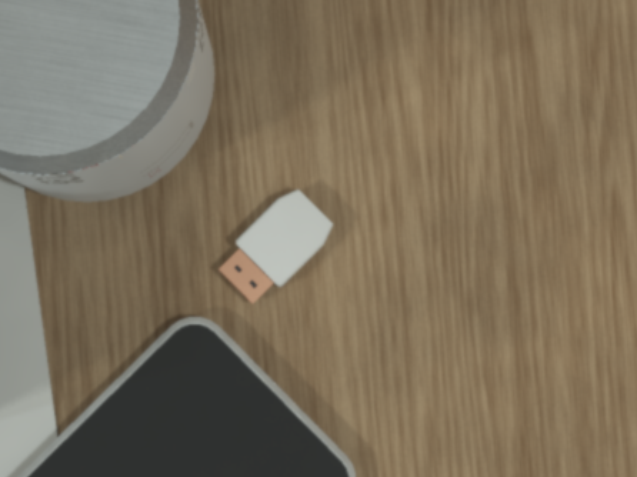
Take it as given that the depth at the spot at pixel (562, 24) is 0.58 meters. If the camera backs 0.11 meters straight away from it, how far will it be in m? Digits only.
0.69
